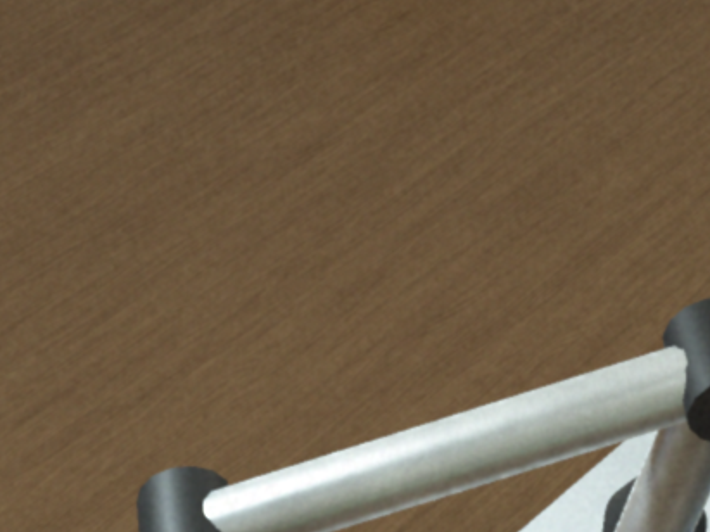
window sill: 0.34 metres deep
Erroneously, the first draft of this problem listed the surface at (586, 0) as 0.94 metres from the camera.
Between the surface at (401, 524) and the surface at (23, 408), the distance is 0.57 metres.
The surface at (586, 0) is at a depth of 3.81 metres.
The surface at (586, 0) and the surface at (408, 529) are 1.23 metres apart.
